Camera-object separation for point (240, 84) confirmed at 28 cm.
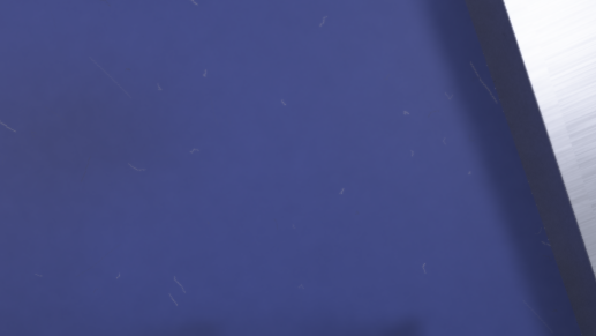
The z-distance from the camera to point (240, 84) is 28 cm.
